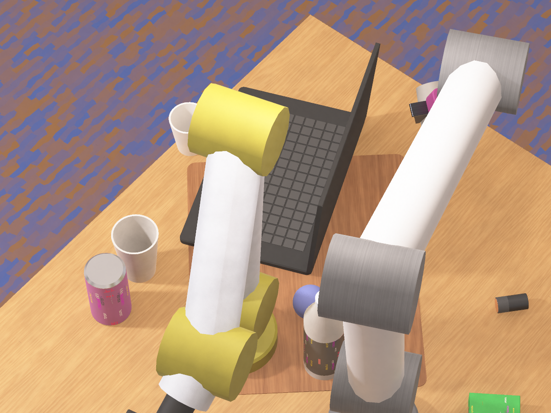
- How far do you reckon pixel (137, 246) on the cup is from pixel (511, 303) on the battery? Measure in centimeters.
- Approx. 61 cm.
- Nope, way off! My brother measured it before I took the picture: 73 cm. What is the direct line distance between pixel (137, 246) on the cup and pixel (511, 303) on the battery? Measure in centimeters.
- 73 cm.
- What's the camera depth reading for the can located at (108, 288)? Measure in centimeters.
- Approx. 345 cm.
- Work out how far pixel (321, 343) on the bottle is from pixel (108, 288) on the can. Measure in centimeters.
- Approx. 41 cm.
